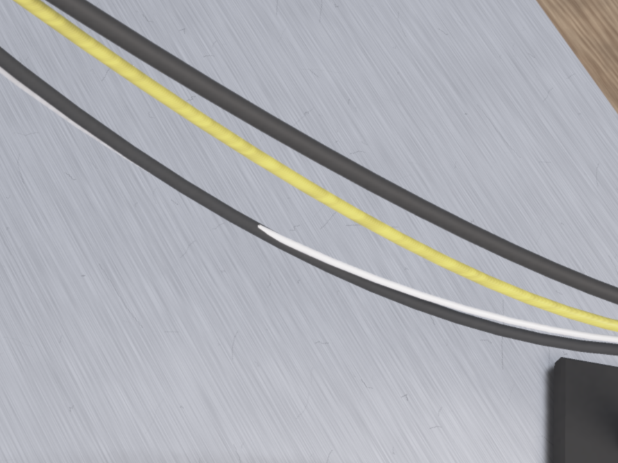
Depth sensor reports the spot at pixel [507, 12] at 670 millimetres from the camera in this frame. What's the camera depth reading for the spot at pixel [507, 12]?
670 millimetres.
